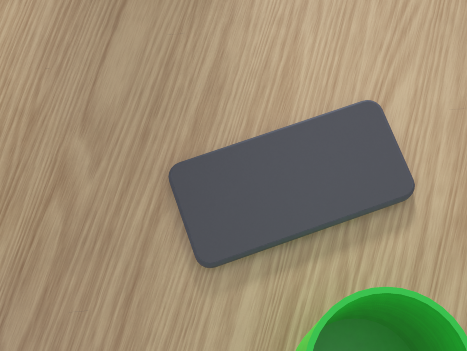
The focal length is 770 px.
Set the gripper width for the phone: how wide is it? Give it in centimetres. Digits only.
6.9

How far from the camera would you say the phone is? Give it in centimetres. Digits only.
47.4

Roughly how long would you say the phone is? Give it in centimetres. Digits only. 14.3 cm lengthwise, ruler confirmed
14.3

